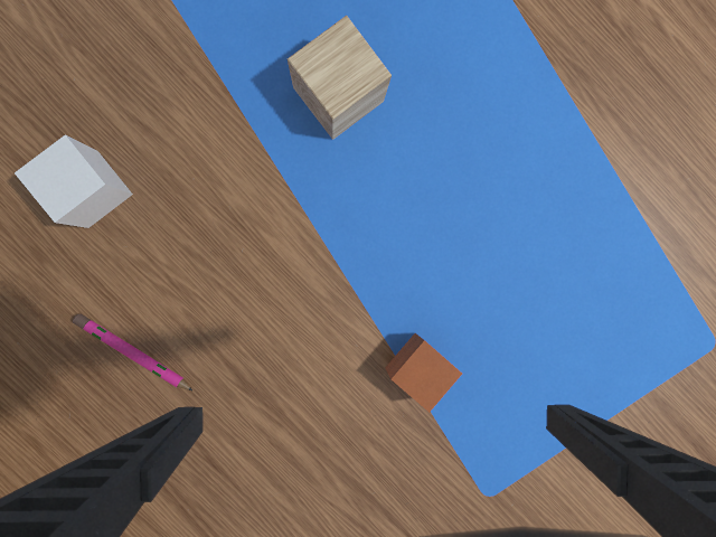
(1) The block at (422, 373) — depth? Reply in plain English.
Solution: 12.7 inches or so.
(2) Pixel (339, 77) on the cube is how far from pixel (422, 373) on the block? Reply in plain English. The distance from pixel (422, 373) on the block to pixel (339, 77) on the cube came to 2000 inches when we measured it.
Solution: That 2000 inches doesn't fit this picture. I'd estimate 8.4 inches.
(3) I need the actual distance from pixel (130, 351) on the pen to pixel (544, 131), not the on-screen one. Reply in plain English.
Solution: They're about 14.4 inches apart.
